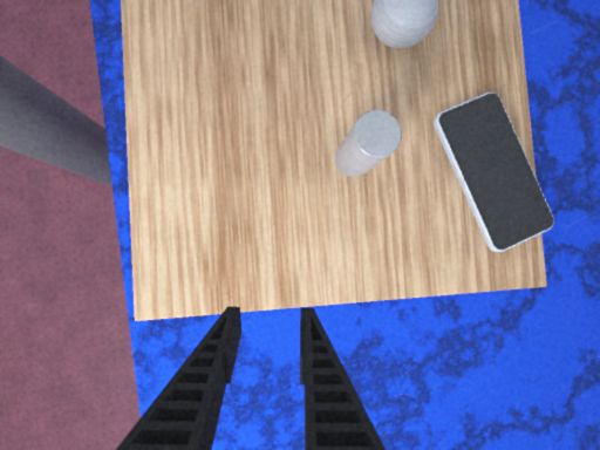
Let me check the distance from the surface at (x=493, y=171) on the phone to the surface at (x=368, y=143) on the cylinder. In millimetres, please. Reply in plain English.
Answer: Roughly 155 mm.
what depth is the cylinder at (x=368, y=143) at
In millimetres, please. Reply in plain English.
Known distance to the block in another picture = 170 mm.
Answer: It's roughly 249 mm from the lens.
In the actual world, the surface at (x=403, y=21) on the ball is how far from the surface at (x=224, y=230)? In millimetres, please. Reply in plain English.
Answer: It comes to 232 mm.
